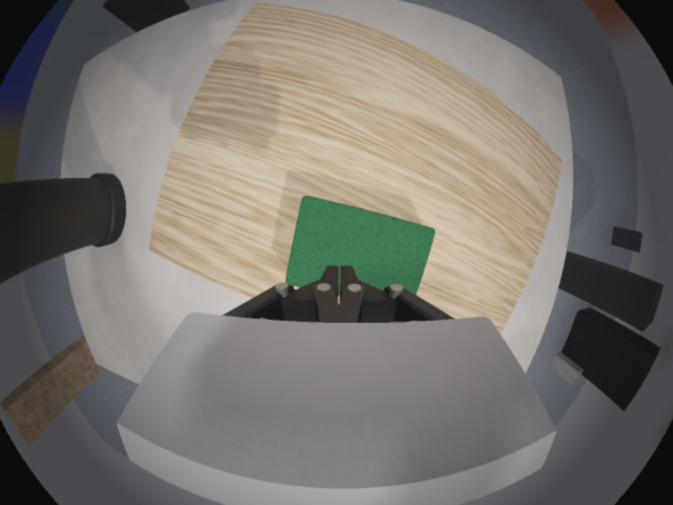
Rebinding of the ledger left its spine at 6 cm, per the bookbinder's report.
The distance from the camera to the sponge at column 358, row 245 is 18 cm.
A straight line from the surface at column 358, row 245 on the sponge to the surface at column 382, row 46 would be 20 cm long.
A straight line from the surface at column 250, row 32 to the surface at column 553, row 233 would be 44 cm long.
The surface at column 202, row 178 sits 19 cm from the camera.
